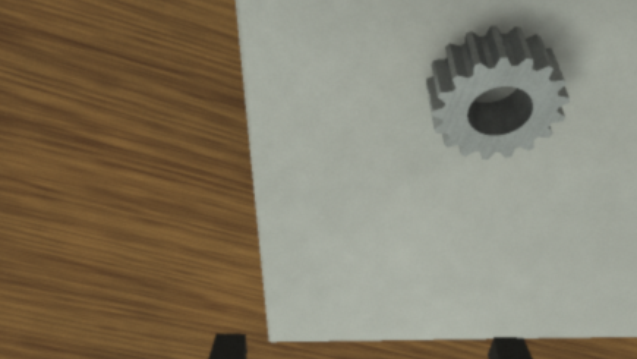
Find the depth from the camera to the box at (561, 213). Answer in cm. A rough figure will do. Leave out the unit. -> 19
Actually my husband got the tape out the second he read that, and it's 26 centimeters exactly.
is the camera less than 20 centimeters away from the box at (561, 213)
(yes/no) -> No
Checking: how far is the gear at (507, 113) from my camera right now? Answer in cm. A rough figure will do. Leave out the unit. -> 22
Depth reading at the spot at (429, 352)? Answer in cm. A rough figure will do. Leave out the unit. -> 46
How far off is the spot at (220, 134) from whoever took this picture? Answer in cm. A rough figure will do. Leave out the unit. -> 33
